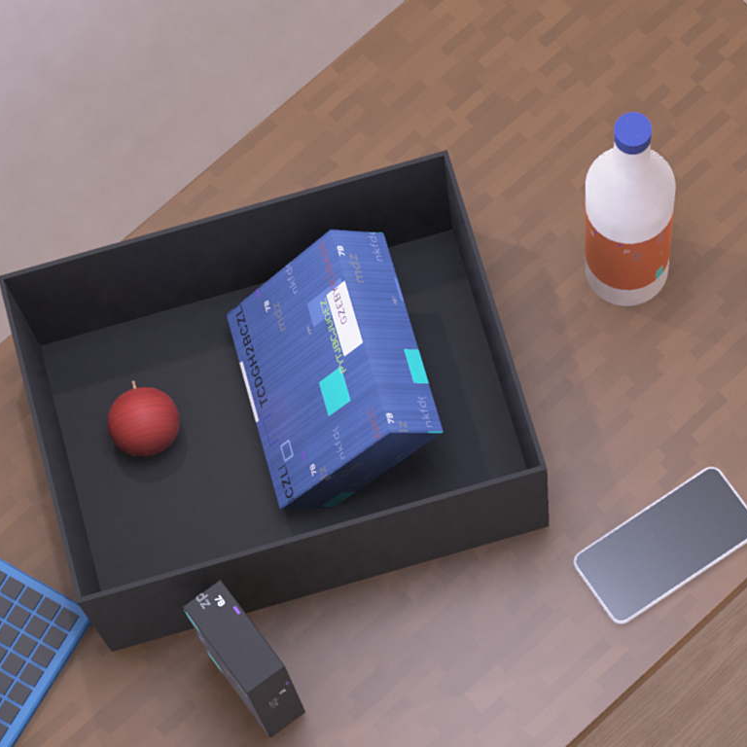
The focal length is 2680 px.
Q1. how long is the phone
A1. Roughly 0.5 feet at its longest.

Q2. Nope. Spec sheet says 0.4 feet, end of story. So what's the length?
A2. It's 0.4 feet long.

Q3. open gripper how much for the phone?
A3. 0.2 feet

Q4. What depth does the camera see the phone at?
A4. 6 feet from the camera.

